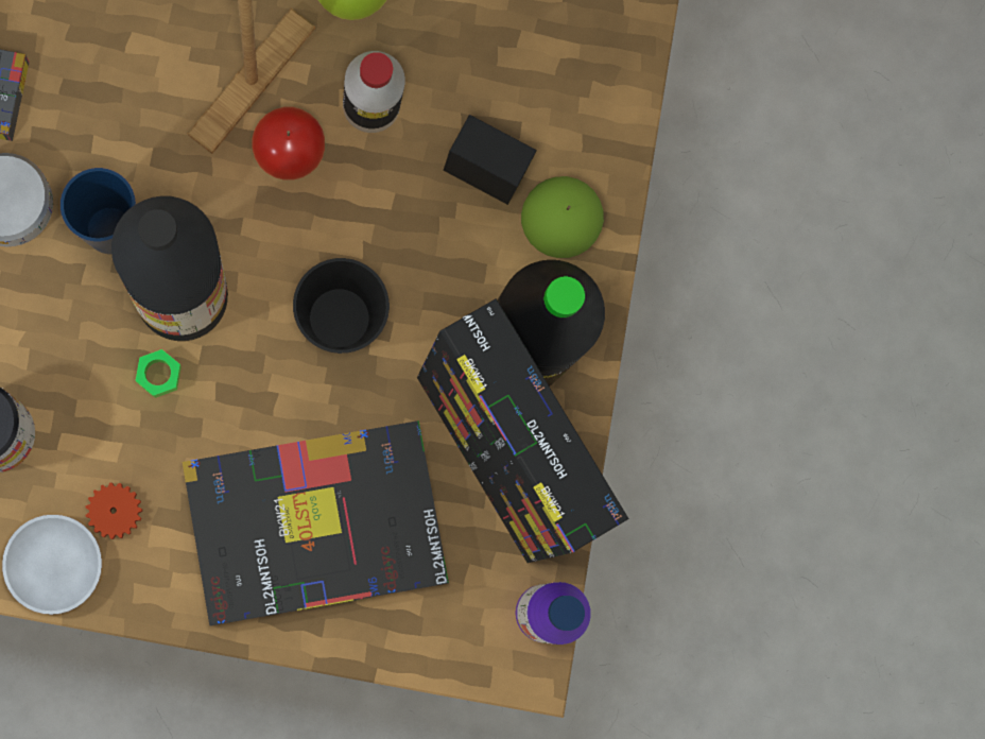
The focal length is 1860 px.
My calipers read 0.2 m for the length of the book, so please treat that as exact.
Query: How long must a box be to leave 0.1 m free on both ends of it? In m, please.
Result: 0.4
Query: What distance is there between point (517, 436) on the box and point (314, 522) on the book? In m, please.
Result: 0.3
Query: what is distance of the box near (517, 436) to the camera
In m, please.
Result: 1.3
